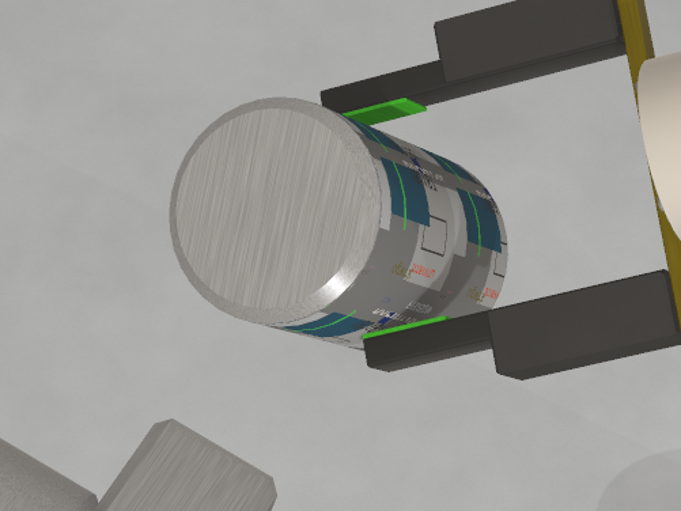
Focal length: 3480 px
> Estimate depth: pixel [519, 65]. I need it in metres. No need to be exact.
About 1.03 m.
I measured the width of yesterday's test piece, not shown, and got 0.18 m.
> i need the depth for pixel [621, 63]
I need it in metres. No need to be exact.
About 1.46 m.
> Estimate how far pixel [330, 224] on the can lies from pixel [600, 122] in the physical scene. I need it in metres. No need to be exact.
About 0.47 m.
